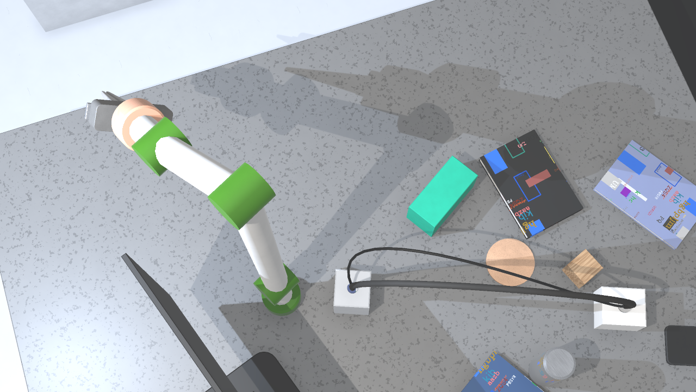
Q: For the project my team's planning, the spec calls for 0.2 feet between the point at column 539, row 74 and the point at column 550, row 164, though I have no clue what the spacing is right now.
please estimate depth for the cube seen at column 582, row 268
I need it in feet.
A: Approximately 5.3 feet.
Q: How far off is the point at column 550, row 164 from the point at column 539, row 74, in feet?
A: Approximately 0.6 feet.
